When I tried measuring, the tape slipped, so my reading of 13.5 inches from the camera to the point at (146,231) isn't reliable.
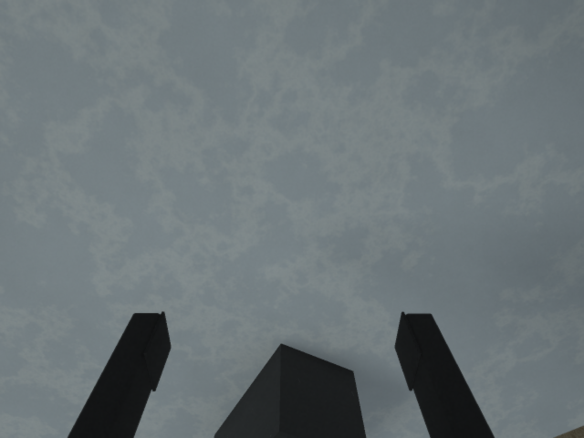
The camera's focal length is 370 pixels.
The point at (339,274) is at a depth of 8.4 inches.
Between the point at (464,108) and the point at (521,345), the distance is 6.7 inches.
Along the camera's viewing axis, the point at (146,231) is 7.8 inches out.
